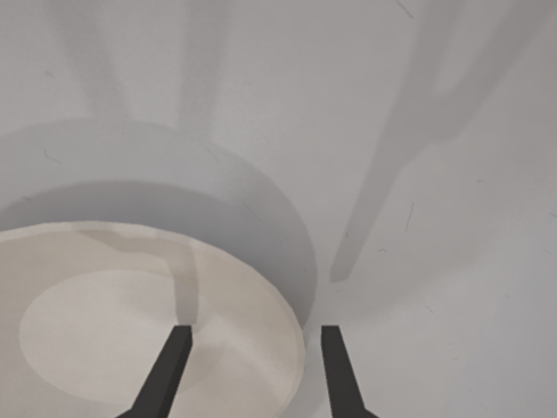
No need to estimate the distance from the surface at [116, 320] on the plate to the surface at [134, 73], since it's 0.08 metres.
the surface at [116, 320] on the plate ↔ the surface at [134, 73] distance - 0.08 metres
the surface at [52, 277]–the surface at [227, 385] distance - 0.075 metres
